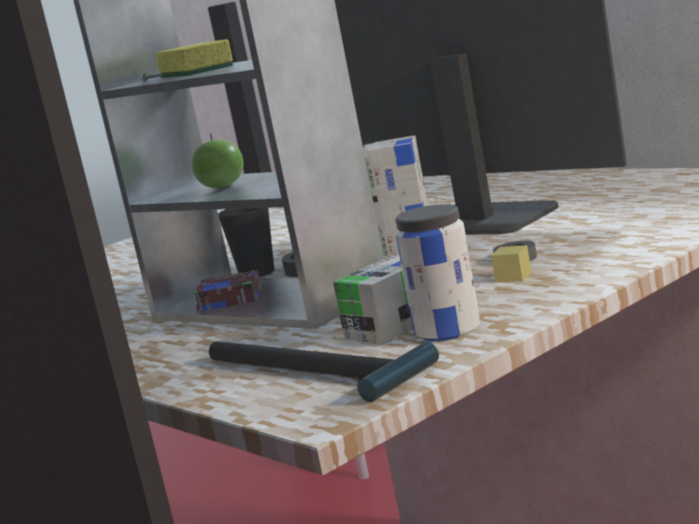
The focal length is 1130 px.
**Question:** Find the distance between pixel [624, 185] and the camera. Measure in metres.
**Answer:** 1.95

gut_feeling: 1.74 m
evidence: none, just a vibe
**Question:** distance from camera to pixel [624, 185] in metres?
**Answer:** 1.95

